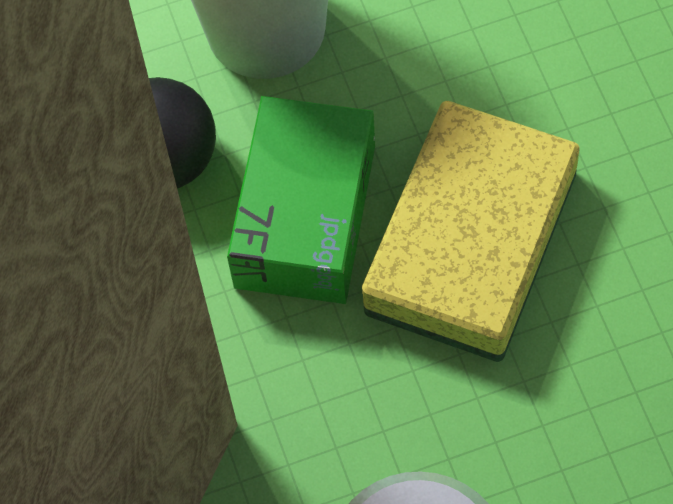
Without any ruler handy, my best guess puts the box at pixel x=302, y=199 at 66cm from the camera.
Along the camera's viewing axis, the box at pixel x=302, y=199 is 75.7cm out.
